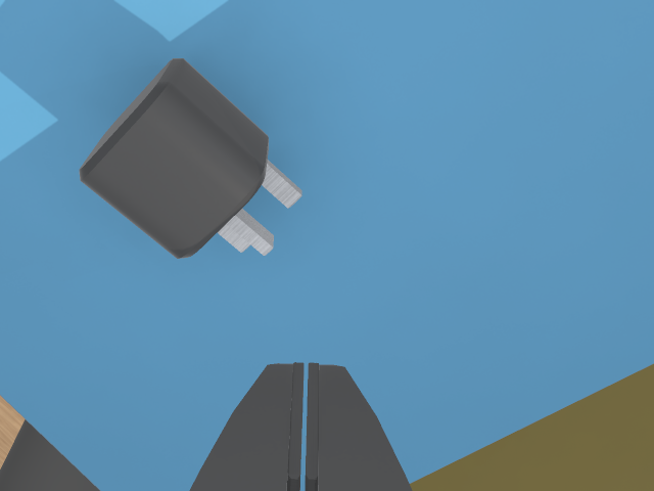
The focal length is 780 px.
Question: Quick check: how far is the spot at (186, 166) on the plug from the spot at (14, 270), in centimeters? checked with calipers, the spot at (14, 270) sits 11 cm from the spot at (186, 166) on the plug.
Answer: 11 cm

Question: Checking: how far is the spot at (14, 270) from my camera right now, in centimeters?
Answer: ~30 cm

